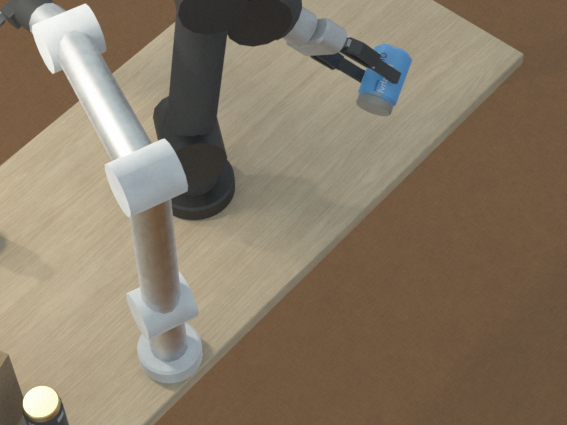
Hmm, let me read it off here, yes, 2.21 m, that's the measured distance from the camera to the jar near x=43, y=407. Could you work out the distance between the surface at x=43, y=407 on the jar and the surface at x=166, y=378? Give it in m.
0.23 m.
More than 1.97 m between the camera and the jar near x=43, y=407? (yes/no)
Yes.
